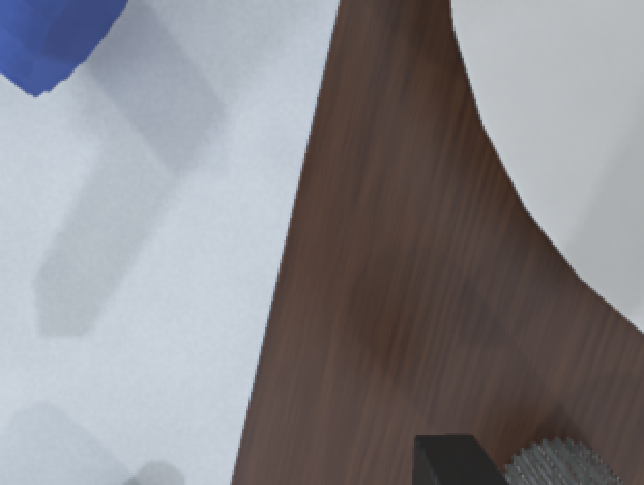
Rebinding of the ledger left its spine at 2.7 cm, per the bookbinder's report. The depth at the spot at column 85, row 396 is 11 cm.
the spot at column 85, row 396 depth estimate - 11 cm
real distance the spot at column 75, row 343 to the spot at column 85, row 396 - 0.9 cm
